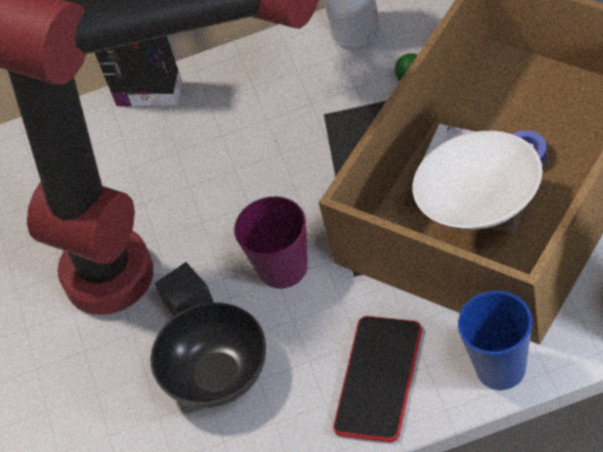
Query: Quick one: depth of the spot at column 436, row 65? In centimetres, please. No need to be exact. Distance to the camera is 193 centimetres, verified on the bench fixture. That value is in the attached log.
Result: 193 centimetres
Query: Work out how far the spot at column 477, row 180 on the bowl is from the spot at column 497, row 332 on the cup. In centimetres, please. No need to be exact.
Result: approximately 18 centimetres
